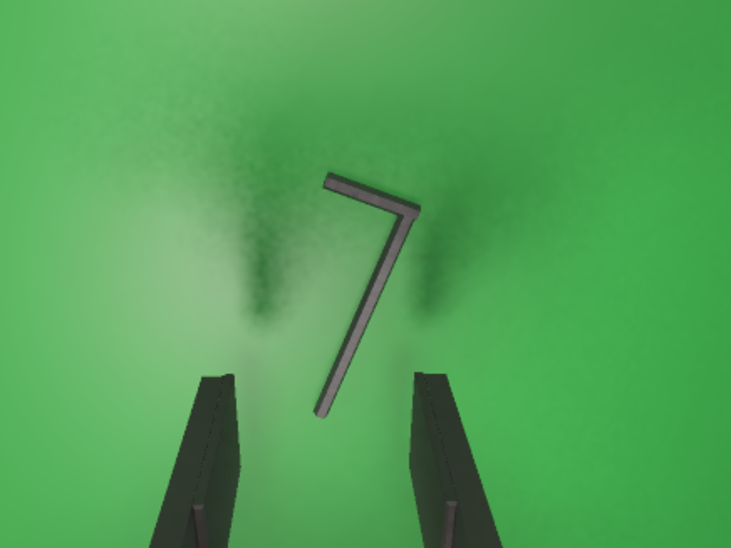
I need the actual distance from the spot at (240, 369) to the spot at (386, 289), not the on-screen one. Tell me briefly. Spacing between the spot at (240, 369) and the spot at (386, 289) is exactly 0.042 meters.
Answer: It comes to 0.042 meters.
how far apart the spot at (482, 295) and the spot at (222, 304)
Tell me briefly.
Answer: It comes to 0.063 meters.
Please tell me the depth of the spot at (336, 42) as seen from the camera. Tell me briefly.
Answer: 0.133 meters.
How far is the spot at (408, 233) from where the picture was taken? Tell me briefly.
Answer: 0.148 meters from the camera.
